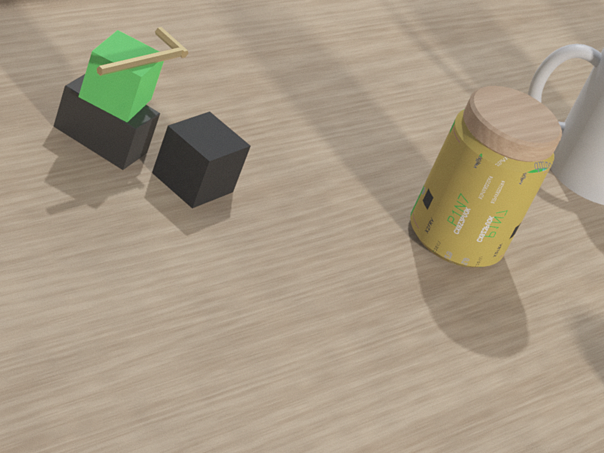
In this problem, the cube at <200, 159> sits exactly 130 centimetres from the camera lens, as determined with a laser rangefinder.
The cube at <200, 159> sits 130 centimetres from the camera.
